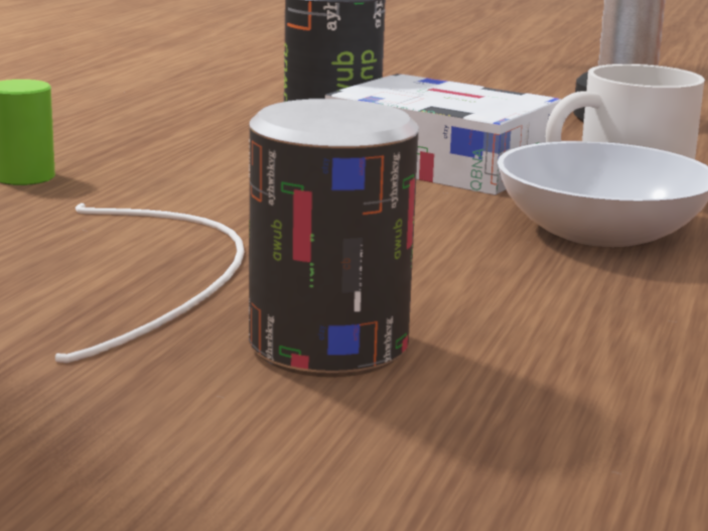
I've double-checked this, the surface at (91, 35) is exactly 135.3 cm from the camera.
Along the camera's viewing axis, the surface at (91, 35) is 135.3 cm out.
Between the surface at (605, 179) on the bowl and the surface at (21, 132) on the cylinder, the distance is 37.1 cm.
